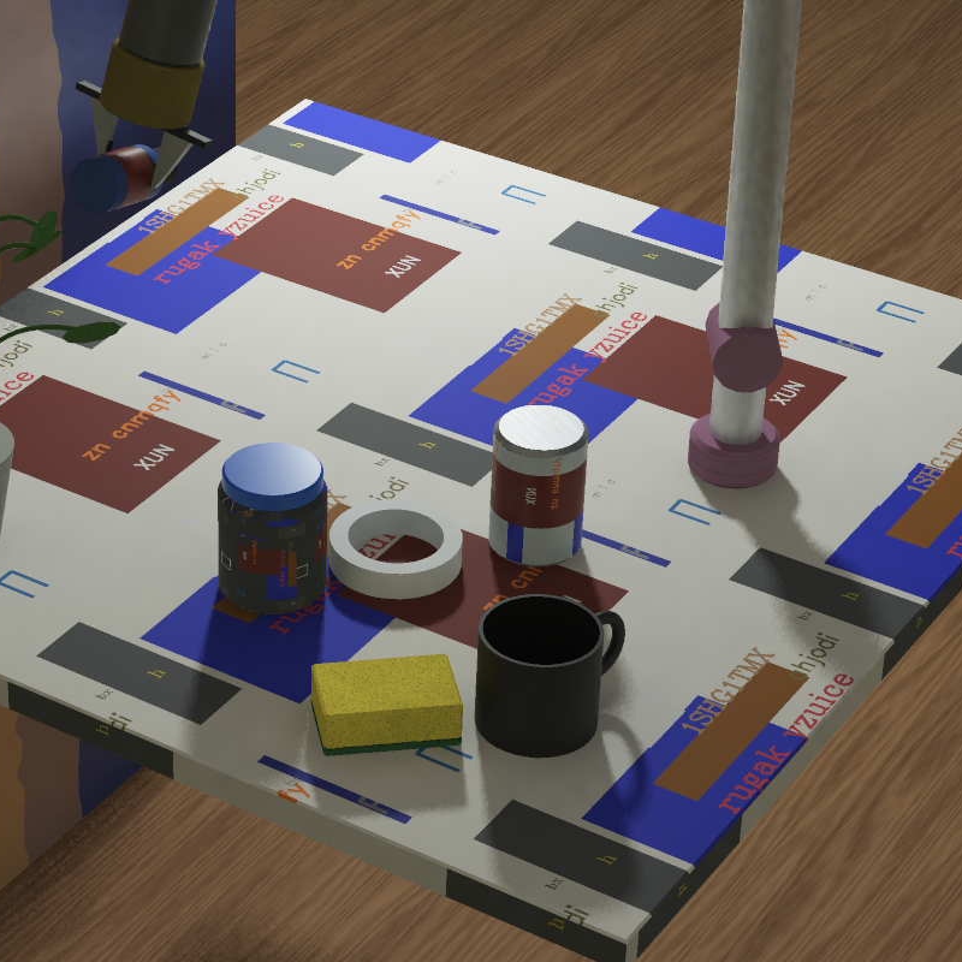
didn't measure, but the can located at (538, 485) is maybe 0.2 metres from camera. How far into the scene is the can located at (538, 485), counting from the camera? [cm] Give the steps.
True span ≈ 7.3 cm
Edge pixels: (491, 484), (584, 488)
Span in the image = √((584 − 491)² + (488 − 484)²) = 93 px
Focal length ≈ 3370 px
Depth = focal length × true span / span in the image = 3370 × 7.3 / 93 = 264.5 cm
